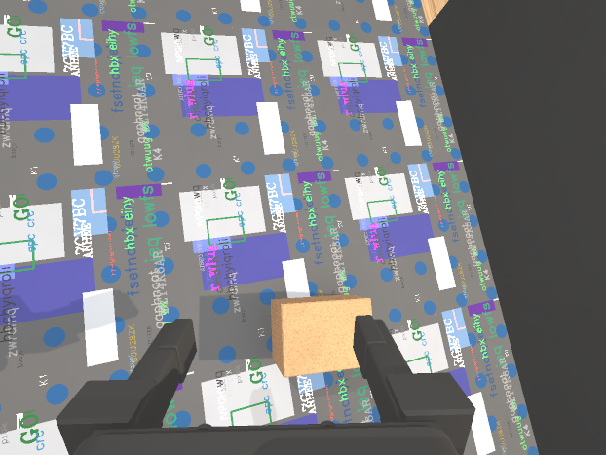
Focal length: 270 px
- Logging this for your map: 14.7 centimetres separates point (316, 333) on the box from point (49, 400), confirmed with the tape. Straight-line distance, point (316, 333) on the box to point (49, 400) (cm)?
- 14.7 centimetres, as you mentioned.
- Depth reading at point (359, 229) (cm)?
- 20.3 centimetres from the camera.
